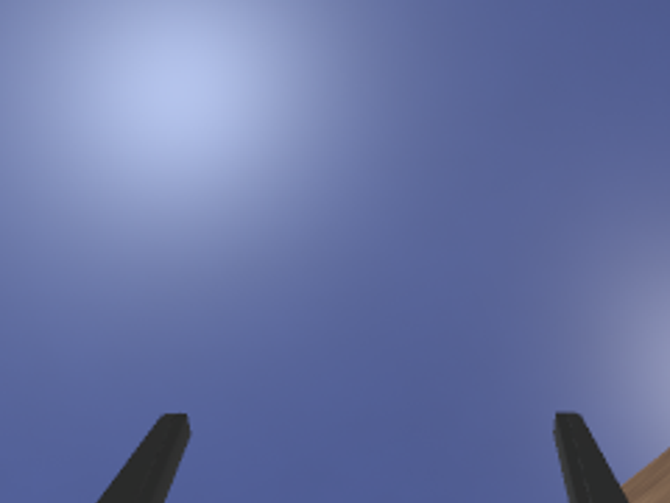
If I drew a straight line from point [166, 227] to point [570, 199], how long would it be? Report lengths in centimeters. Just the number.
11.7
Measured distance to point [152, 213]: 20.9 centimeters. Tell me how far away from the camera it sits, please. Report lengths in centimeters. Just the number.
20.9
